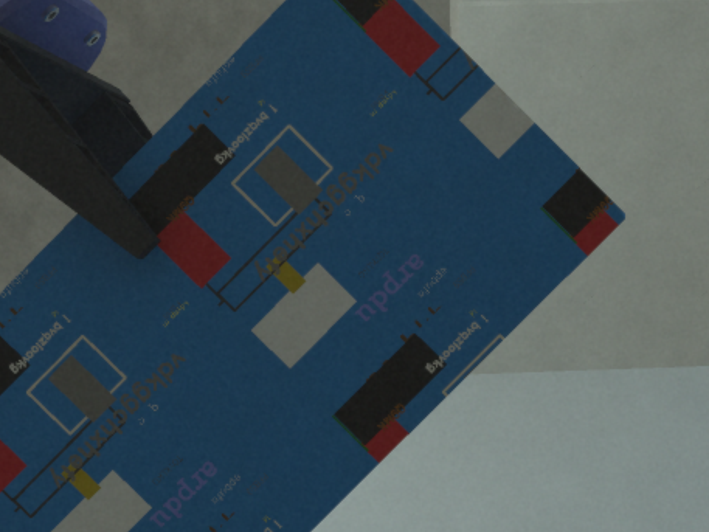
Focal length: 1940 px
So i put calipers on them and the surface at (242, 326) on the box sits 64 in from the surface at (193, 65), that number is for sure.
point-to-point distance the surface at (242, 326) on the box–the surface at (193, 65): 64 in
